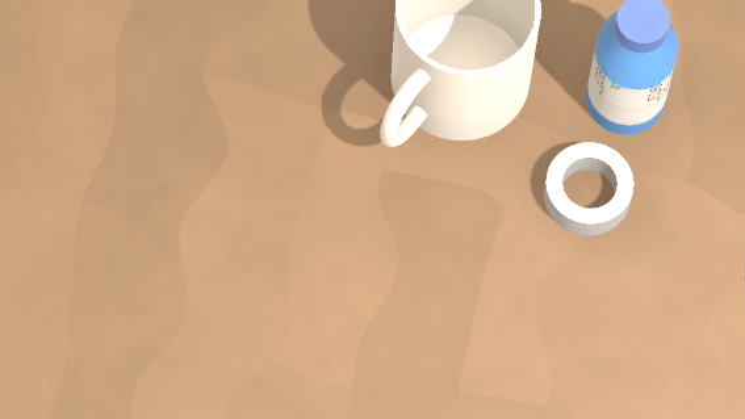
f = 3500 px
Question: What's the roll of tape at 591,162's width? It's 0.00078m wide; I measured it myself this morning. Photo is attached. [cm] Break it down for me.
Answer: 0.00078m can't be right, so I'll go by the picture.
Depth ≈ 203.7 cm
Edges: (544, 188), (632, 188)
Apparent size = 632 - 544 = 88 px
Physical size = depth * apparent size / focal length = 203.7 * 88 / 3500 = 5.1 cm
